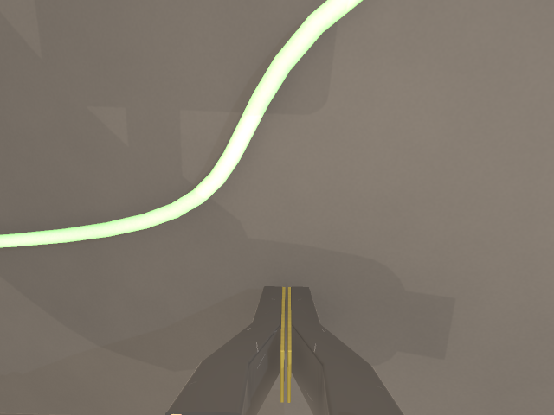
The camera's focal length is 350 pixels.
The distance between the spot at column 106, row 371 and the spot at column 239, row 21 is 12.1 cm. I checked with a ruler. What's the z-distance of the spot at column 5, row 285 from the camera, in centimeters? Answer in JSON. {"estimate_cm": 12.4}
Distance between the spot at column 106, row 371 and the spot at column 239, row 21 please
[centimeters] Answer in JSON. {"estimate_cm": 12.1}
